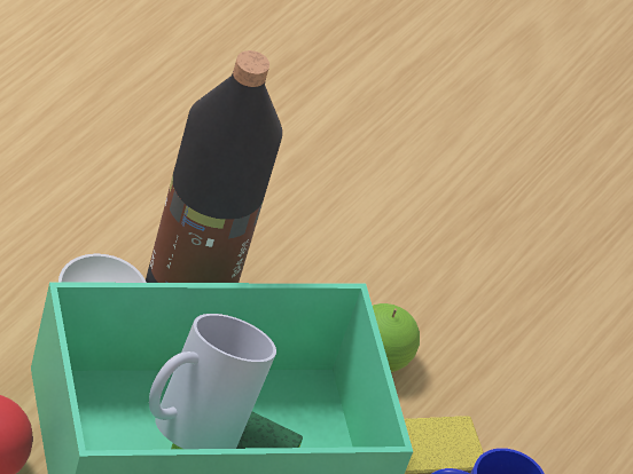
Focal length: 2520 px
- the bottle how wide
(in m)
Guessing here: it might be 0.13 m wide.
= 0.08
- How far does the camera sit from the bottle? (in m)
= 2.28
